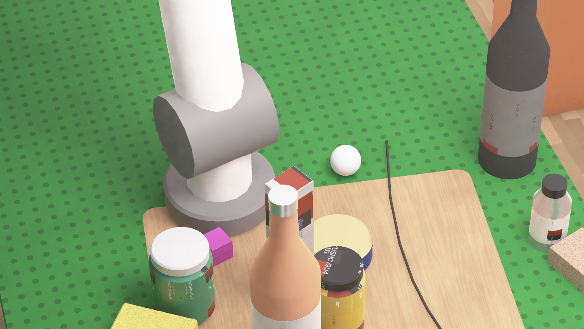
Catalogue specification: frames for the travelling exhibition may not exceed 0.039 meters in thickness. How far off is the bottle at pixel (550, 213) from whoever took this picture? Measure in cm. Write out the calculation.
Physical span ≈ 4.6 cm
Opposite edges: (531, 210), (570, 215)
Span in pixels = √((570 − 531)² + (215 − 210)²) = 39 px
Focal length ≈ 1600 px
Depth = focal length × physical span ÷ span in pixels = 1600 × 4.6 ÷ 39 = 188.7 cm
